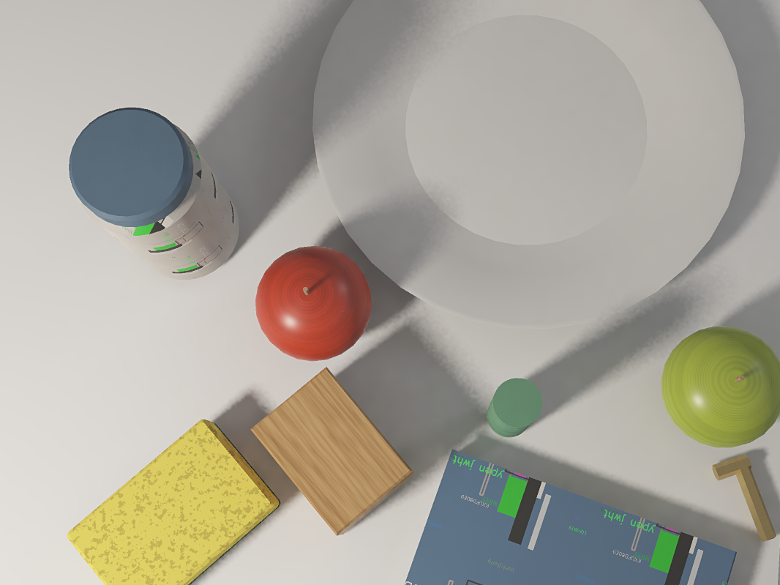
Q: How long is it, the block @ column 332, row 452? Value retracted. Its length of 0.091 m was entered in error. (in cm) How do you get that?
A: Distance from the camera ≈ 59.4 cm
Opposite edges: (288, 398), (376, 505)
Span in the image = √((376 - 288)² + (505 - 398)²) = 139 px
Focal length ≈ 1100 px
True span = distance from the camera · span in the image / focal length = 59.4 · 139 / 1100 = 7.5 cm
